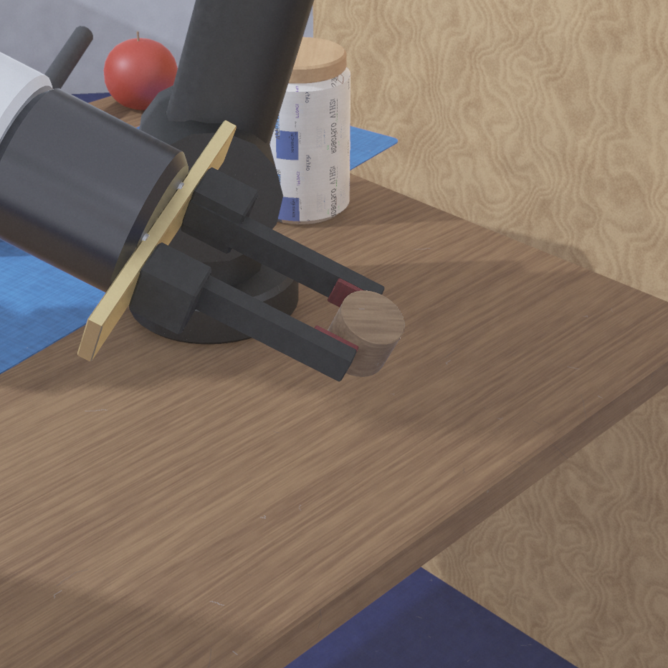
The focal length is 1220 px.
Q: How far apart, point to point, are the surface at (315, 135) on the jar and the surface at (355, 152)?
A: 191 mm
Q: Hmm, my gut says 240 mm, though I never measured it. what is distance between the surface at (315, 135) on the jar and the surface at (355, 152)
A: 191 mm
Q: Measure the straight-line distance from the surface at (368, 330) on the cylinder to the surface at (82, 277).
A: 113 mm
